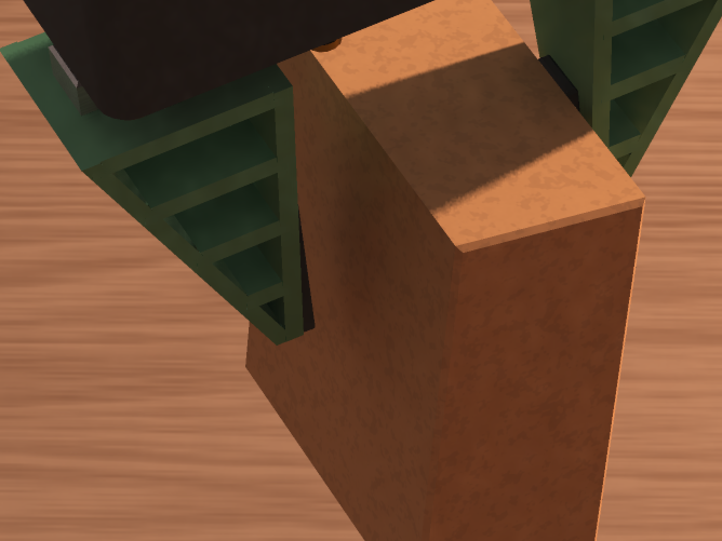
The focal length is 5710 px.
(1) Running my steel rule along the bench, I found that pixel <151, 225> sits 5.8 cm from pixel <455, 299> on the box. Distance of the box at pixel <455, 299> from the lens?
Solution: Roughly 104.3 cm.
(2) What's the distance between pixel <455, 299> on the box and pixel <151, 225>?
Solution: 5.8 cm.
